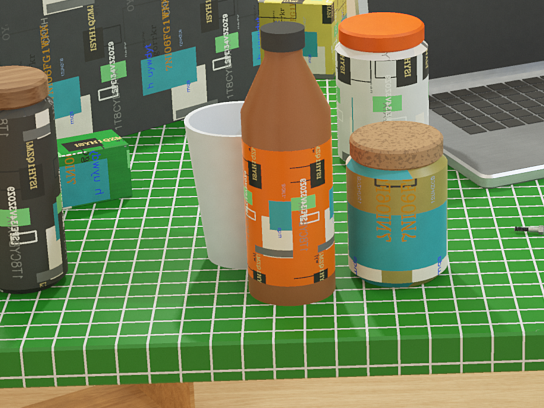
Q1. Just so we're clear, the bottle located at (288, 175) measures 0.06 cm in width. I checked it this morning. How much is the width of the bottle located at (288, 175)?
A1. I think there's been a mix-up: it looks like 0.06 meters, not 0.06 cm.

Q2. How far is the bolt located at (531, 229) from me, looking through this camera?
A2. 1.36 meters

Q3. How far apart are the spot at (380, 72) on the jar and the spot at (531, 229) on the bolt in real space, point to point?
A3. 0.19 meters

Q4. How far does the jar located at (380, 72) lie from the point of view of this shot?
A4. 1.45 meters

